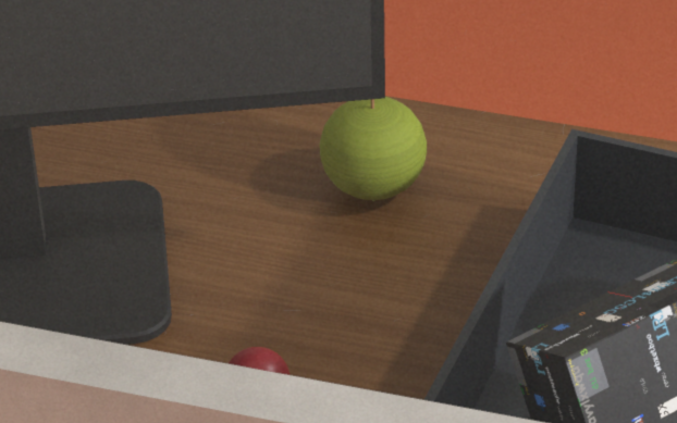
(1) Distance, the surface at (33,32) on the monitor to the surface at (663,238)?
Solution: That's roughly 0.46 m.
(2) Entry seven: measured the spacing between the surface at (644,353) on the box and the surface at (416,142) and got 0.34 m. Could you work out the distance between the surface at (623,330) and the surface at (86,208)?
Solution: It comes to 0.47 m.
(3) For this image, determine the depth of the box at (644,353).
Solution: 1.26 m.
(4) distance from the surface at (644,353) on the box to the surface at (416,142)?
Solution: It's 0.34 m.
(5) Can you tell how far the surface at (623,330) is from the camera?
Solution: 1.25 m.
